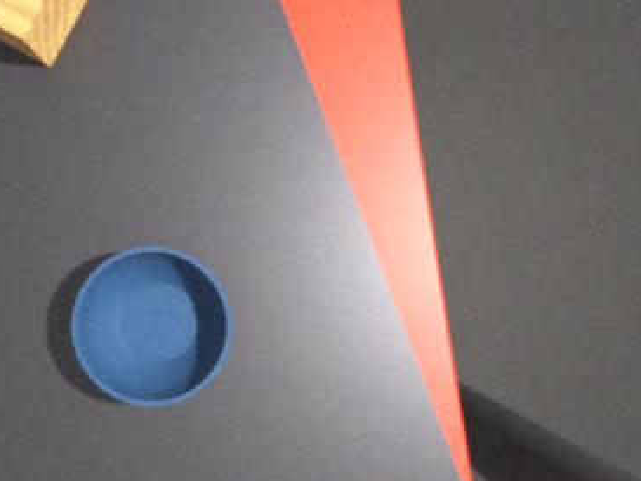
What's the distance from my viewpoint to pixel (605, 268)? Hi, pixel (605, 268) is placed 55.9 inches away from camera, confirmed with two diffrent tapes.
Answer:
55.9 inches
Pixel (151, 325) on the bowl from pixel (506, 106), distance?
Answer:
44.7 inches
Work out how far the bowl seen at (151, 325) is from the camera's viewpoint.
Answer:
16.8 inches
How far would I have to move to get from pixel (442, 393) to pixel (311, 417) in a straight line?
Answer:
3.3 inches
